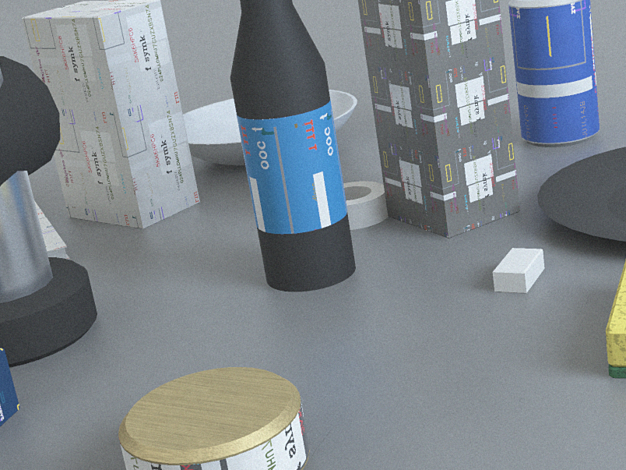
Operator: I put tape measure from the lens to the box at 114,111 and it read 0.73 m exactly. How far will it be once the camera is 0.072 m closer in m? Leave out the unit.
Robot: 0.658
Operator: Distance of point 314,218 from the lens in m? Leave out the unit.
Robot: 0.602
